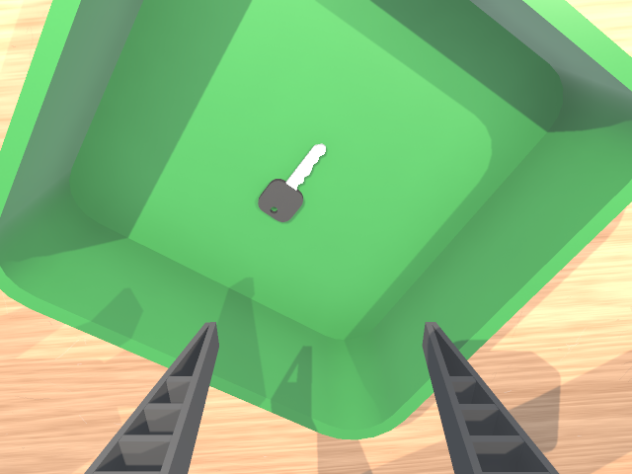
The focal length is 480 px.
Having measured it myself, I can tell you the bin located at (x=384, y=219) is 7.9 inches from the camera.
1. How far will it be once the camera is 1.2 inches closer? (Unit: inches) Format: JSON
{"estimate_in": 6.7}
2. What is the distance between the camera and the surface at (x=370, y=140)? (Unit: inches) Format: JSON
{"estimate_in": 7.3}
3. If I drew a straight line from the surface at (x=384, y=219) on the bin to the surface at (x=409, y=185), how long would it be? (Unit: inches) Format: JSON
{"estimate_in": 0.7}
